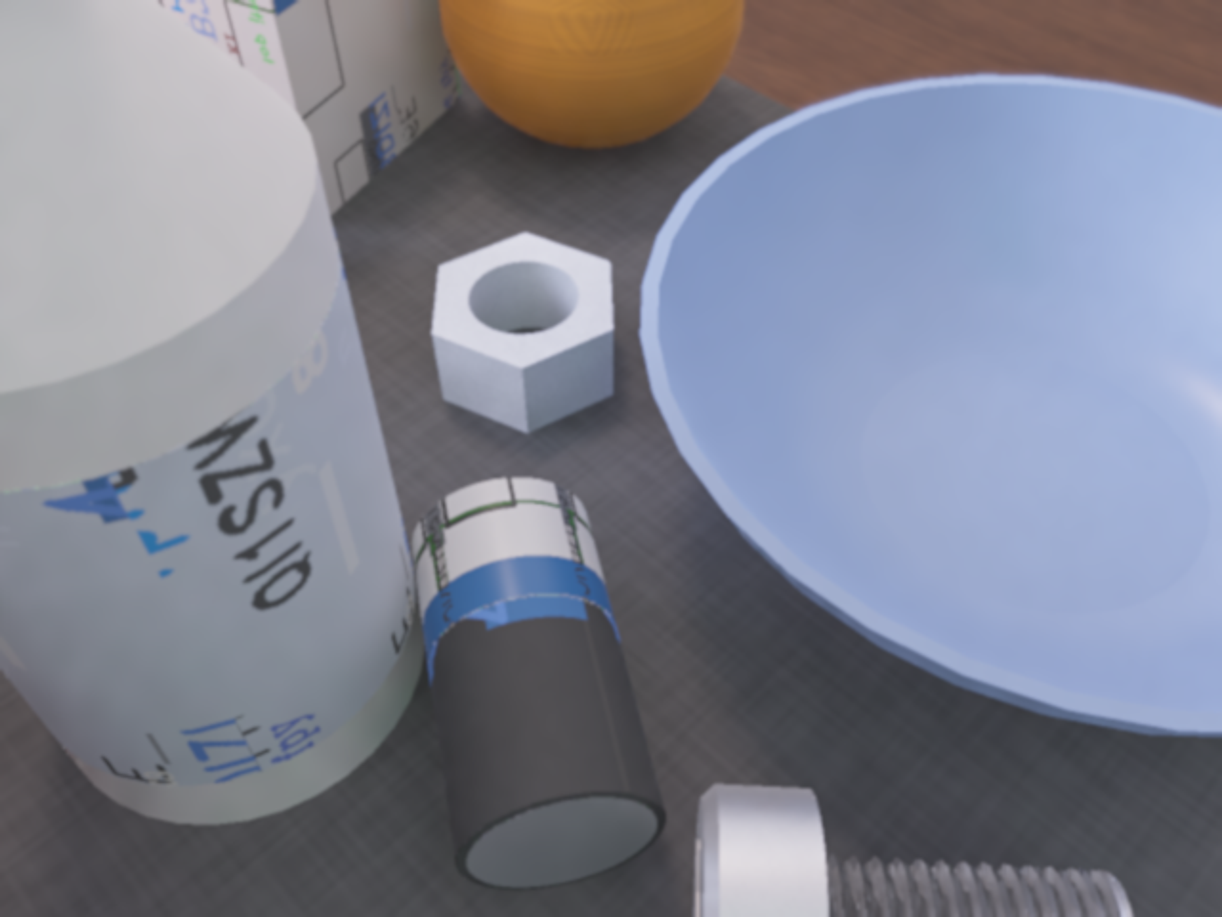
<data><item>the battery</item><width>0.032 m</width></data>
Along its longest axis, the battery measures 0.068 m.
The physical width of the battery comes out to 0.032 m.
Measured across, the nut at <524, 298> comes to 0.038 m.
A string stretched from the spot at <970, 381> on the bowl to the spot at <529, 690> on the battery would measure 0.137 m.
